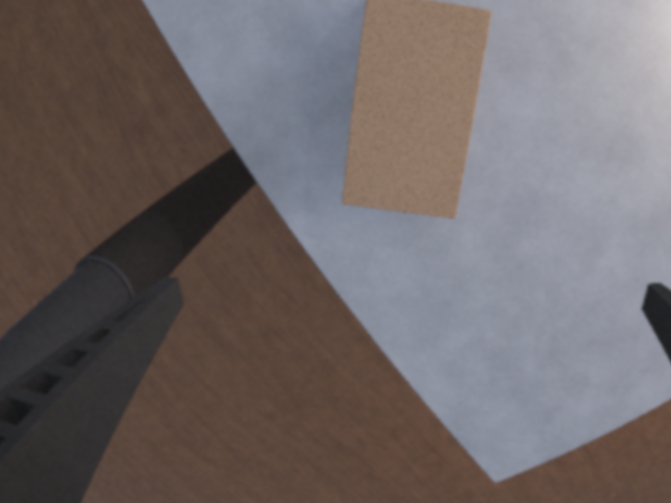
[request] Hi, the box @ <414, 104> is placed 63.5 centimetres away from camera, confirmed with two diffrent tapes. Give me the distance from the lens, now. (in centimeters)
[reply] 63.5 centimetres
